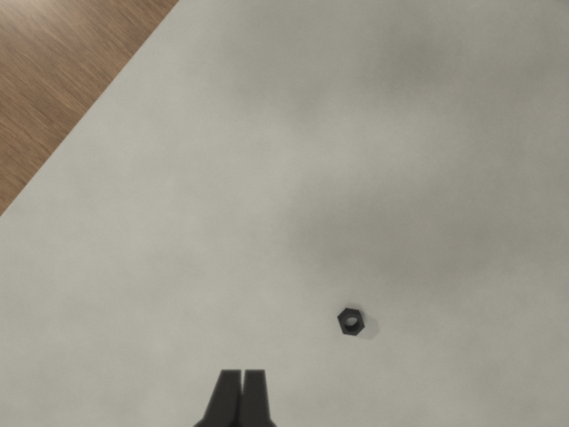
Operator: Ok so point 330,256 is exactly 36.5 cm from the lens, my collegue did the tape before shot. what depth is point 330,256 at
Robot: The stated value is 36.5 cm.
